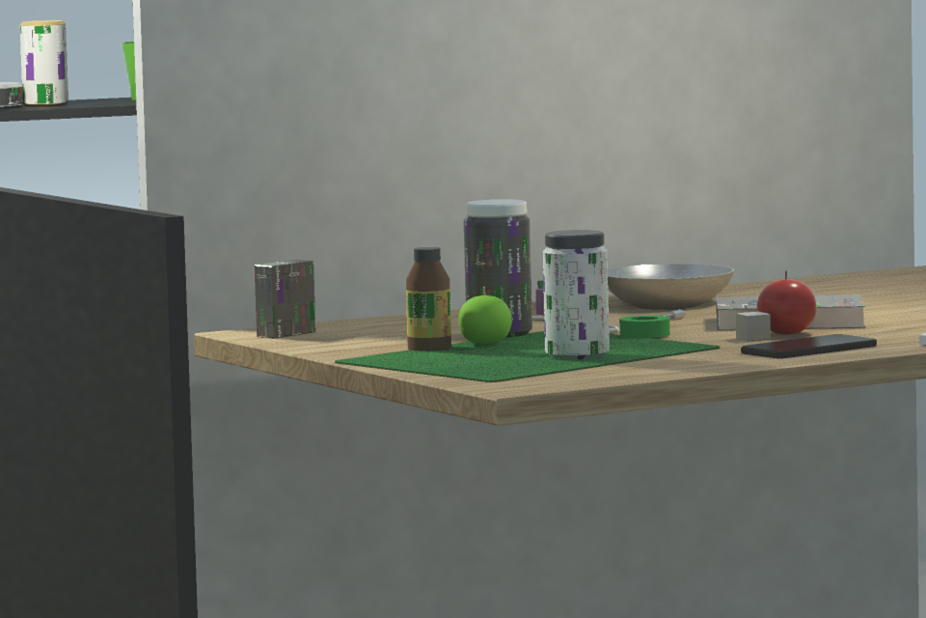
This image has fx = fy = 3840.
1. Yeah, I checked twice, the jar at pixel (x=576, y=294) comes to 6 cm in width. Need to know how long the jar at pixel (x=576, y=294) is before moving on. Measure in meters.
About 0.12 meters
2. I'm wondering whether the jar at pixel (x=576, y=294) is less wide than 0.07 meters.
Yep
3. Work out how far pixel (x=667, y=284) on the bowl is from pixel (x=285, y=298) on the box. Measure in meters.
About 0.41 meters
